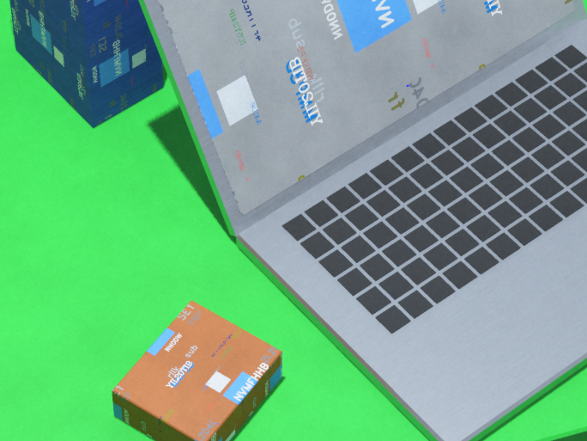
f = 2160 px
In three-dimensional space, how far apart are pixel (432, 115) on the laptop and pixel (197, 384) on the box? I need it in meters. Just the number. 0.28
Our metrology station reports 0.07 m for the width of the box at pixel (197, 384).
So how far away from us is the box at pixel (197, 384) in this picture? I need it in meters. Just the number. 1.25
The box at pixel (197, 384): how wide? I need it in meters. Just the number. 0.07
